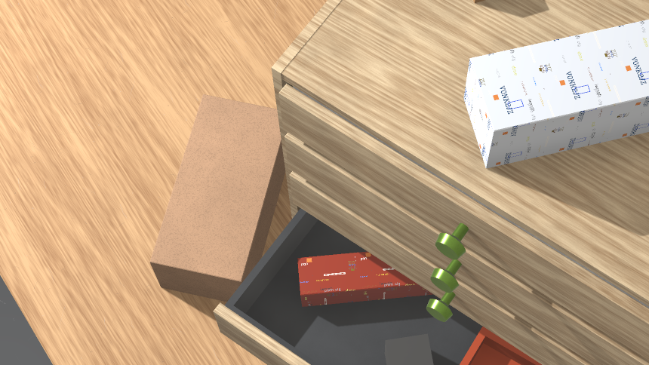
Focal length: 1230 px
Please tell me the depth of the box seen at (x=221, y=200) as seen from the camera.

About 143 cm.

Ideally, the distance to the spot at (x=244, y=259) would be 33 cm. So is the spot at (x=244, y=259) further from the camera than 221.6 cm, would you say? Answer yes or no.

No.

